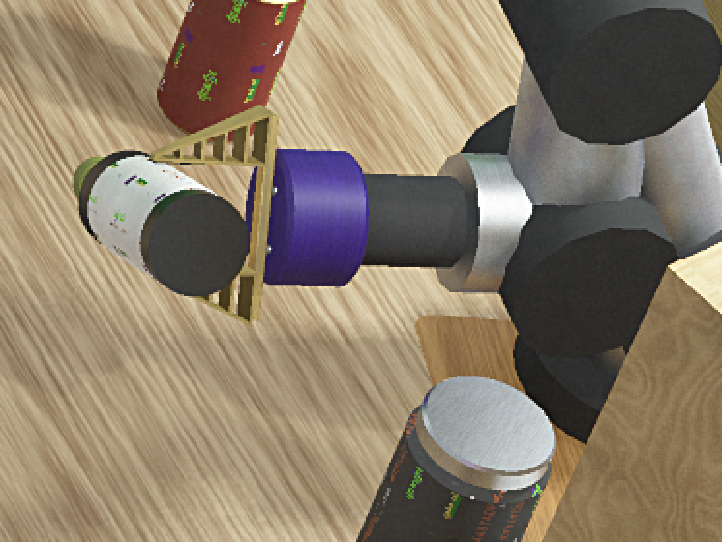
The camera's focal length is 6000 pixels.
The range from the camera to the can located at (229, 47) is 3.61 metres.
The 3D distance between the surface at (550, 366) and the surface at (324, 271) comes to 0.22 metres.
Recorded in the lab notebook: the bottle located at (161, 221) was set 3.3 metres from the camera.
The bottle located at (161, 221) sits 3.3 metres from the camera.
